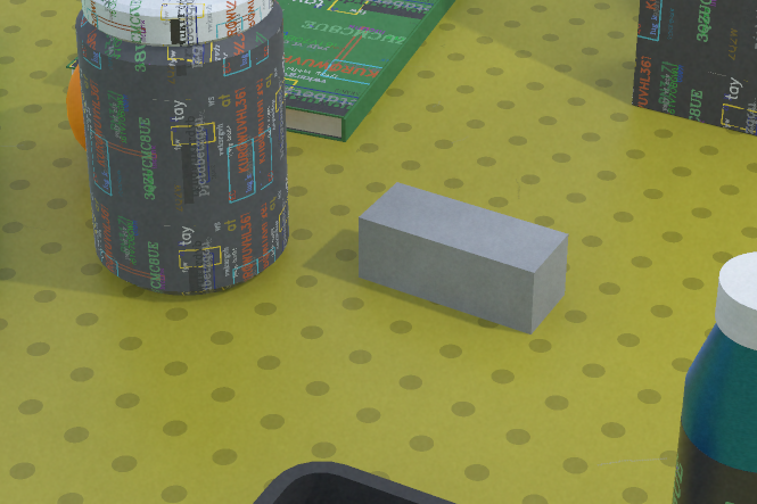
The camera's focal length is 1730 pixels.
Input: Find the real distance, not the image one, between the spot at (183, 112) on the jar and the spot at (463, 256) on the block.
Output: The straight-line distance between the spot at (183, 112) on the jar and the spot at (463, 256) on the block is 120 millimeters.
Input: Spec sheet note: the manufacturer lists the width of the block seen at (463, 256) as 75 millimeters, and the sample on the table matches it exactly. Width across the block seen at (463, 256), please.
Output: Measured across, the block seen at (463, 256) comes to 75 millimeters.
